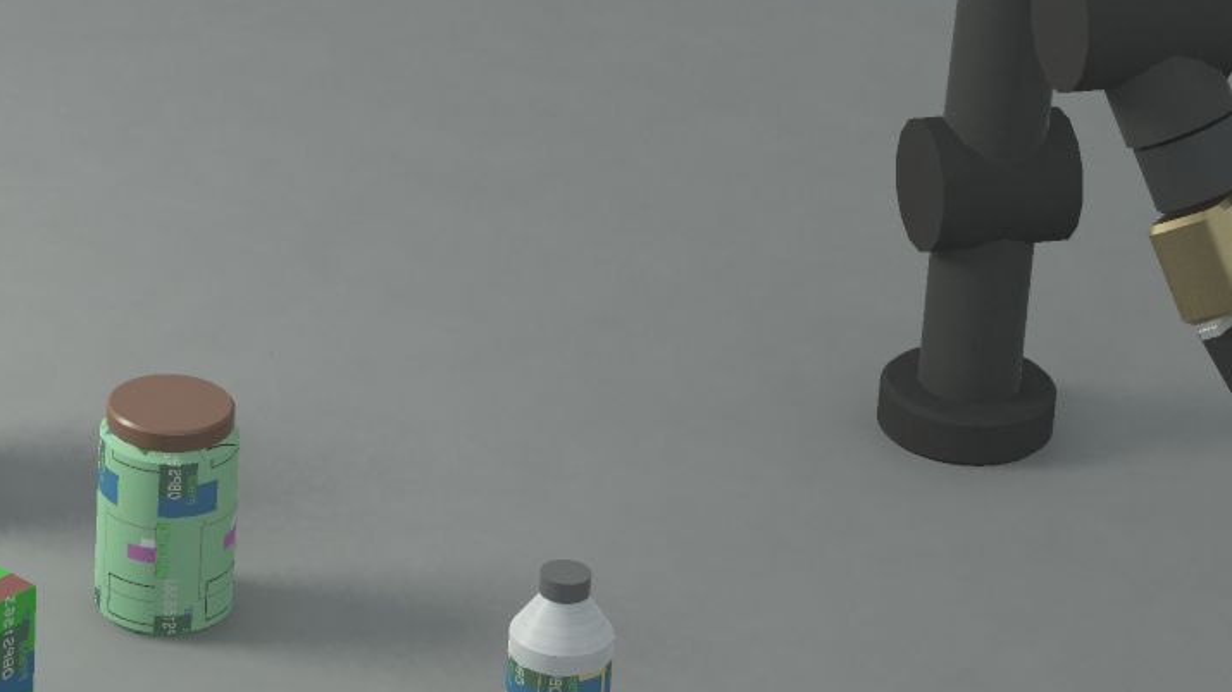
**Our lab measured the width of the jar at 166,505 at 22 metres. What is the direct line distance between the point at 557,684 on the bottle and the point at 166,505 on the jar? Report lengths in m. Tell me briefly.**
It comes to 0.28 metres.

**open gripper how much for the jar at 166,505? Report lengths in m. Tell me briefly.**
Roughly 0.08 metres. The 22 metres figure must have the wrong number or unit.

